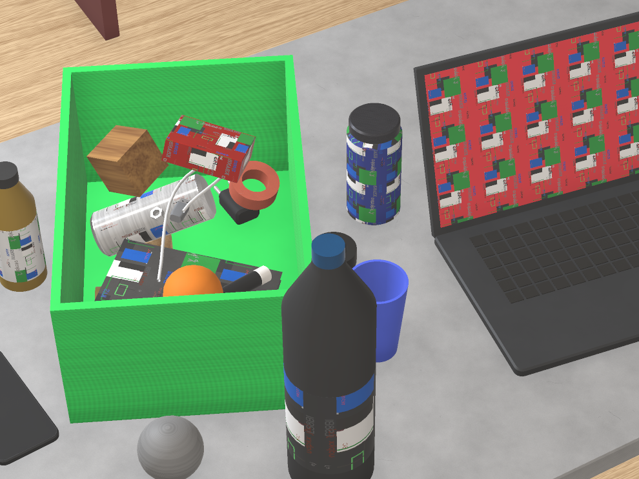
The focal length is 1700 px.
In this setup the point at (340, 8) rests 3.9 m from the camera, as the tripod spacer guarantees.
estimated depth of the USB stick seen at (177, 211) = 2.1 m
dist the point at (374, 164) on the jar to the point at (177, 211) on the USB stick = 0.3 m
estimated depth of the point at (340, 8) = 3.9 m
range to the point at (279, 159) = 2.3 m
